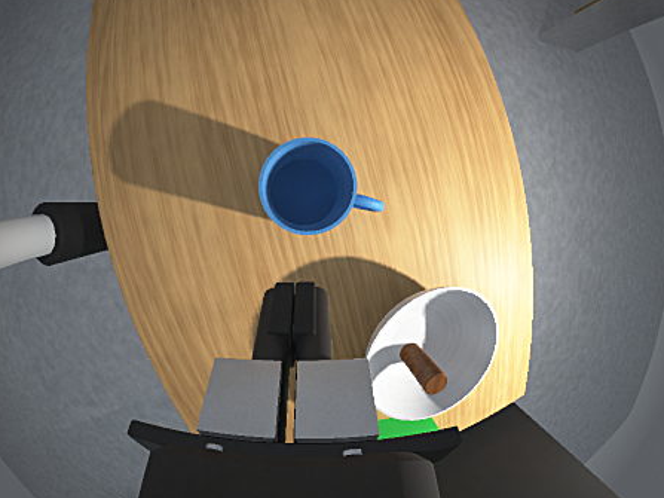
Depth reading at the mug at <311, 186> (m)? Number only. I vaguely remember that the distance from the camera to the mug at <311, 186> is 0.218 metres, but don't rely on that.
0.301
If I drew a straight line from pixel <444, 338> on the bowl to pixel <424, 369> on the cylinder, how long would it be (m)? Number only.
0.086
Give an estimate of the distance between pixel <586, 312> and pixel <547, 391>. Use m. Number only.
0.626
